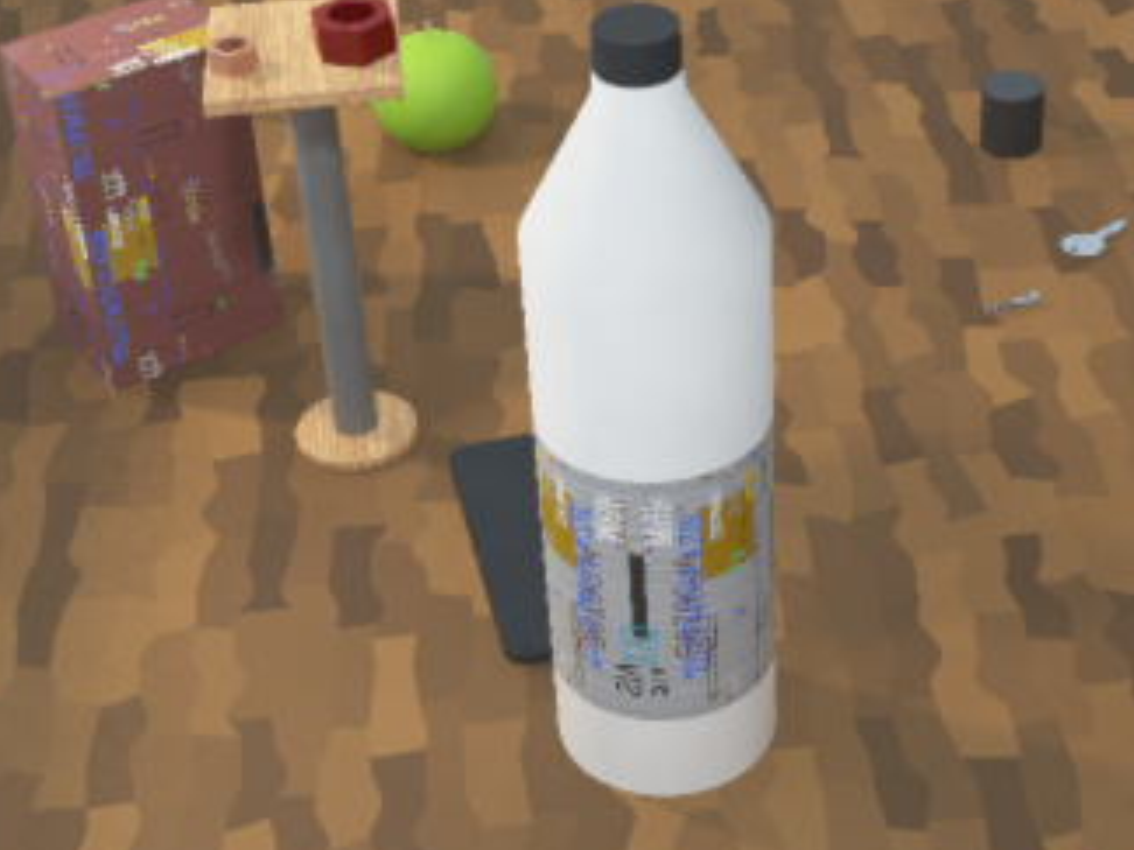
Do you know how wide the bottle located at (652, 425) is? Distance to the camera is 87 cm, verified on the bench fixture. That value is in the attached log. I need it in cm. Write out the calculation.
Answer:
Depth ~ 87.0 cm (as stated)
Edges: (535, 399), (773, 397)
Span in the image = sqrt((773 - 535)**2 + (399 - 397)**2) = 238 px
Focal length ~ 2310 px
True span = depth * span in the image / focal length = 87.0 * 238 / 2310 = 9.0 cm
